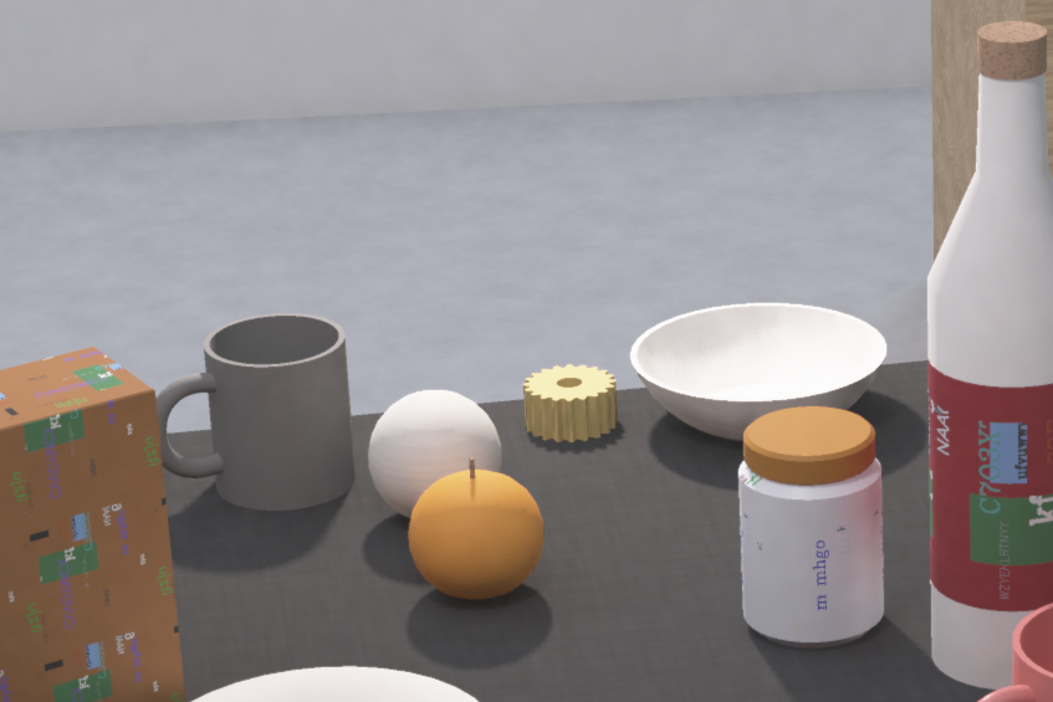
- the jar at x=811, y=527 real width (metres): 0.06
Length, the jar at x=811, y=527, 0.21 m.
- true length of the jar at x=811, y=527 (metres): 0.21
